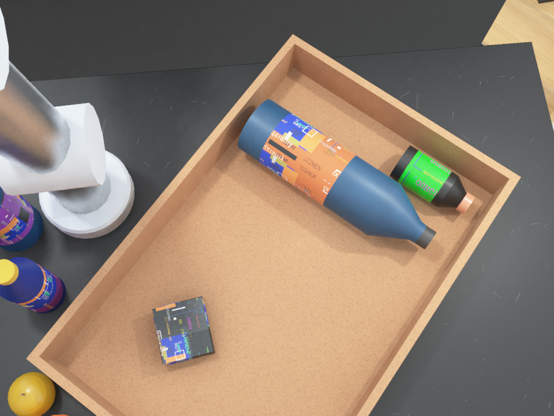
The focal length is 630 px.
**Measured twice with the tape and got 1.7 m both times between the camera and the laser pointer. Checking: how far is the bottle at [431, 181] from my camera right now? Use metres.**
0.917 m.

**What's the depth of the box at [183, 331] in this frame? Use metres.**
0.875 m.

